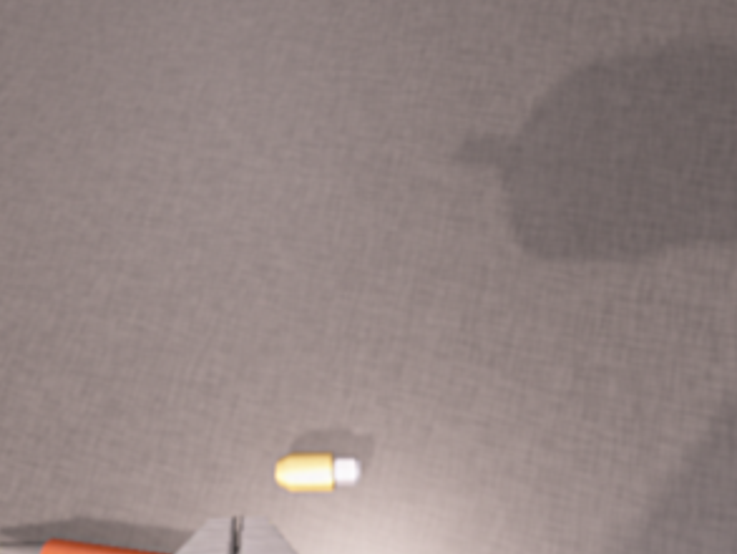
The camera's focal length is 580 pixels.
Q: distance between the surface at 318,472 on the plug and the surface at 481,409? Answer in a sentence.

Between the surface at 318,472 on the plug and the surface at 481,409, the distance is 10 cm.

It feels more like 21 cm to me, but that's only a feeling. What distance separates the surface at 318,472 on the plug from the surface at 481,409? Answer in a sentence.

The 3D distance between the surface at 318,472 on the plug and the surface at 481,409 comes to 10 cm.

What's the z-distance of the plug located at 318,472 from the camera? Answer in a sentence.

The camera sees the plug located at 318,472 at a depth of 28 cm.

